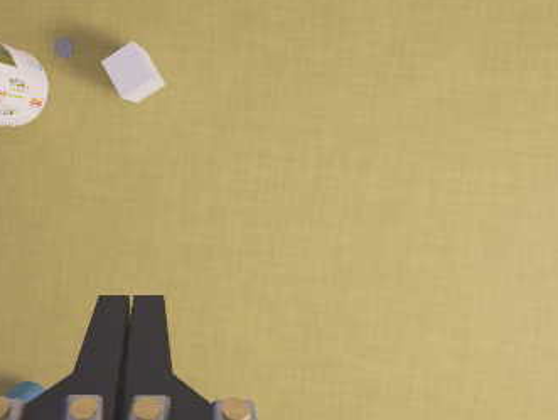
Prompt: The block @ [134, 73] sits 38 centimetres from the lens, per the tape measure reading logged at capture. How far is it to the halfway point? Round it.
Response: 19 centimetres

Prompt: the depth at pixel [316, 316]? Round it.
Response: approx. 46 centimetres

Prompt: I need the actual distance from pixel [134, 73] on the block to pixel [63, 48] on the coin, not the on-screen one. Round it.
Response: approx. 10 centimetres

